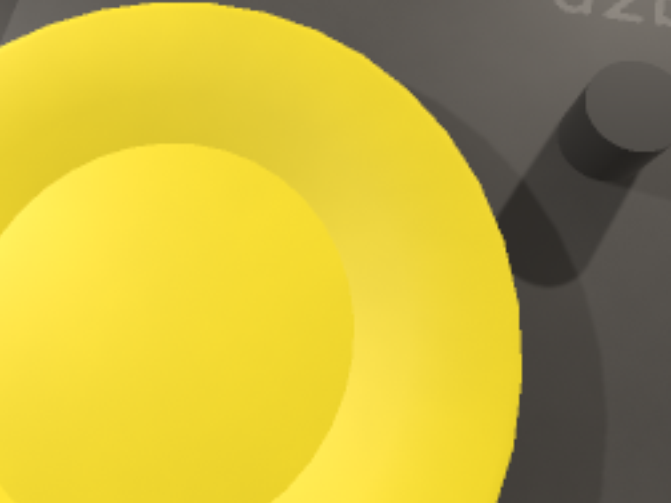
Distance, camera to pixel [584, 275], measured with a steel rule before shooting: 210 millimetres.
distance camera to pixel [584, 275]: 210 millimetres
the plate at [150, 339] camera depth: 202 millimetres
